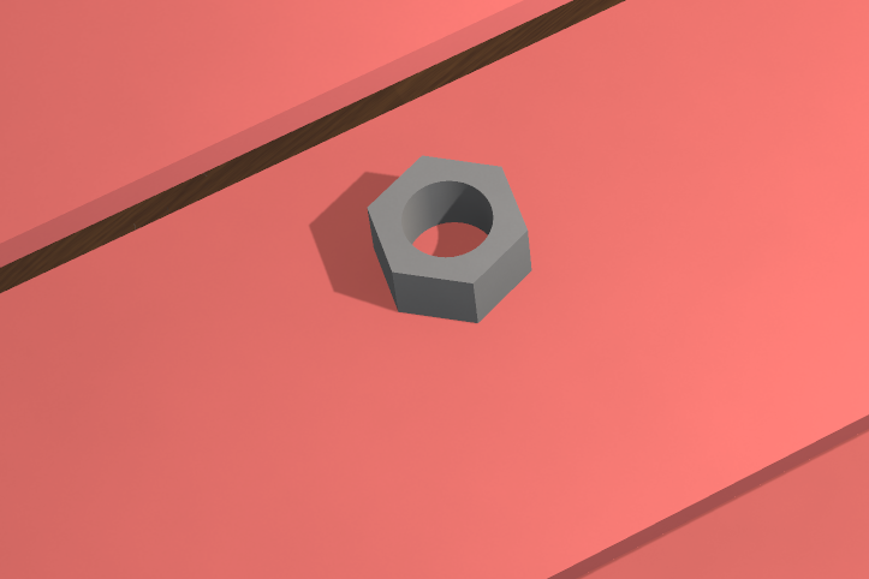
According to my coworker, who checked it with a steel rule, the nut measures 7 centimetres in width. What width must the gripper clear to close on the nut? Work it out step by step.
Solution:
Real size = 7.0 cm, as given
Answer: 7.0 cm
